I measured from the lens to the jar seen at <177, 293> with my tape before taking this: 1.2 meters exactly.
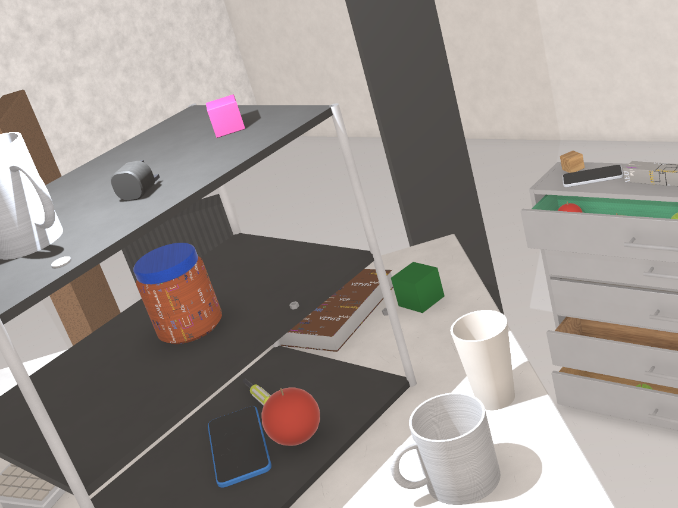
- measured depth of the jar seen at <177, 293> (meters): 1.2
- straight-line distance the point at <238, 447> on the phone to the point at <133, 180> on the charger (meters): 0.47
